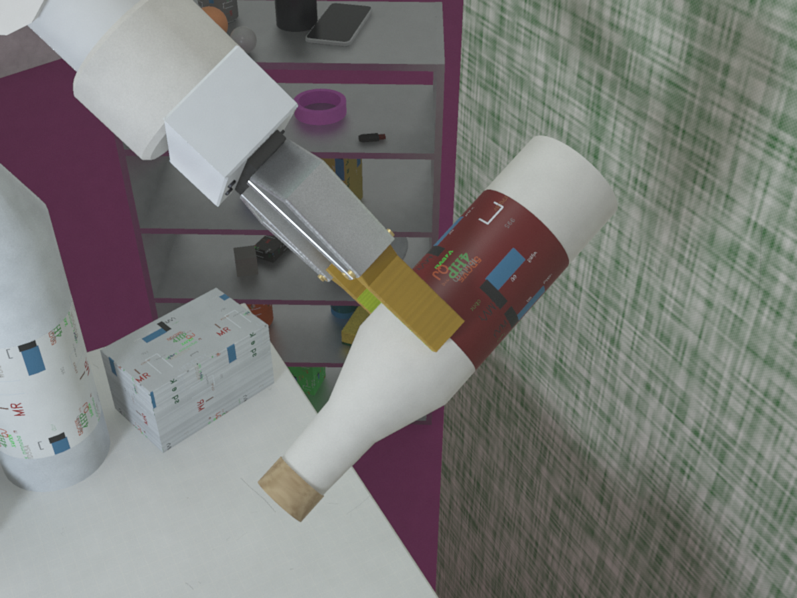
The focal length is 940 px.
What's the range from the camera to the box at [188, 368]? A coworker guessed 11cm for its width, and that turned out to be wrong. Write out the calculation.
Real span ≈ 10.0 cm
Edge pixels: (160, 318), (222, 415)
Apparent span = √((222 - 160)² + (415 - 318)²) = 115 px
Distance from the camera = focal length × real span / apparent span = 940 × 10.0 / 115 = 81.7 cm
